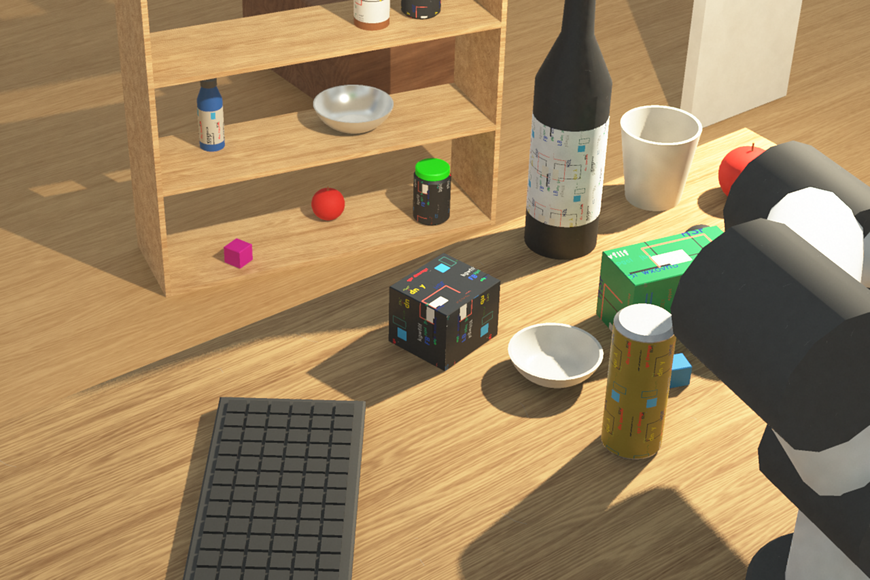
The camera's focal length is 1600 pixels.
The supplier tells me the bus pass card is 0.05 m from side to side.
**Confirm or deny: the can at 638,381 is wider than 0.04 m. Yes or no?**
yes

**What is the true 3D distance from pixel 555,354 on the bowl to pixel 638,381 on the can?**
0.18 m

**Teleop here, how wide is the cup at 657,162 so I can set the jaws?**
0.07 m

